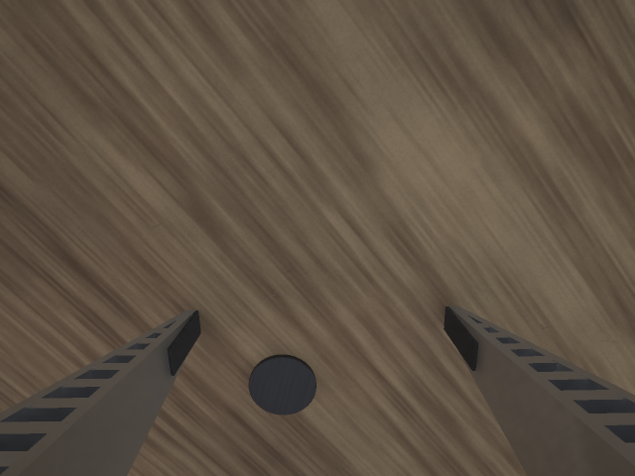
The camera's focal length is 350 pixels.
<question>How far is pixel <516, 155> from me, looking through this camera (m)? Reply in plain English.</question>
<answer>The camera is separated from pixel <516, 155> by 0.102 meters.</answer>
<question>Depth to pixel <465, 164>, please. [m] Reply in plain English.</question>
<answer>Relative to the camera, pixel <465, 164> sits at a depth of 0.103 meters.</answer>
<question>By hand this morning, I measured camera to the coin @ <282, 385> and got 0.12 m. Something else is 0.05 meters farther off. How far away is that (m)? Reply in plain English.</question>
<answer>That would be 0.17 meters.</answer>
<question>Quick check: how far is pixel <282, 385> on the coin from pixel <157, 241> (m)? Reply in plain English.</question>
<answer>The segment joining pixel <282, 385> on the coin and pixel <157, 241> has a length of 0.063 meters.</answer>
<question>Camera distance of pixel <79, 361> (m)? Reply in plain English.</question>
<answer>The distance between the lens and pixel <79, 361> is 0.12 meters.</answer>
